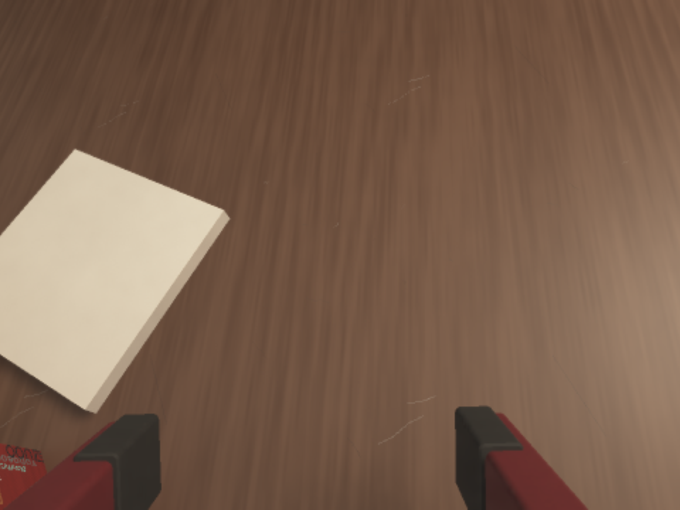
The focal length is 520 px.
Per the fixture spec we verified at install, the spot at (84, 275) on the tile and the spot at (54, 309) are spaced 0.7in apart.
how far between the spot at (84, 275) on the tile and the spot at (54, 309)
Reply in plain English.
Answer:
The 3D distance between the spot at (84, 275) on the tile and the spot at (54, 309) comes to 0.7in.
